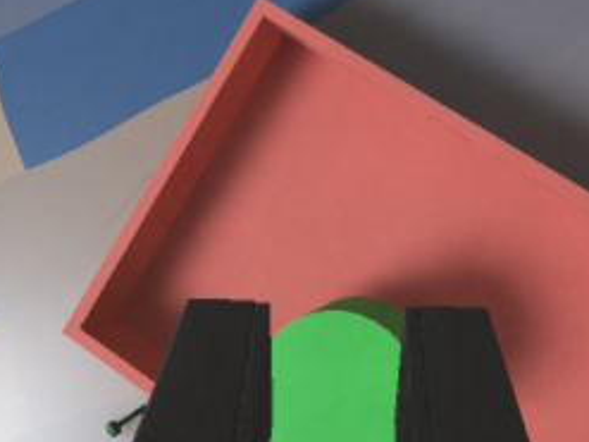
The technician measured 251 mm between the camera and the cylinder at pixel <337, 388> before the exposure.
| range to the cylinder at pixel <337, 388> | 251 mm |
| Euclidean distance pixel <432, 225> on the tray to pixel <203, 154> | 85 mm |
